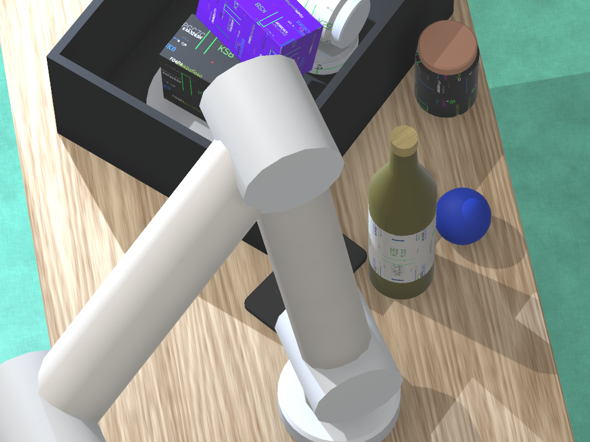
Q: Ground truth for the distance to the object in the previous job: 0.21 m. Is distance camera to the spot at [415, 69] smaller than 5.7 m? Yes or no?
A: yes
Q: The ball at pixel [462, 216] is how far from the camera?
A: about 4.07 m
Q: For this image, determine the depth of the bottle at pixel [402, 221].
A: about 3.93 m
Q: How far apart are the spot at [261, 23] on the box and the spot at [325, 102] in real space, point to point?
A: about 0.12 m
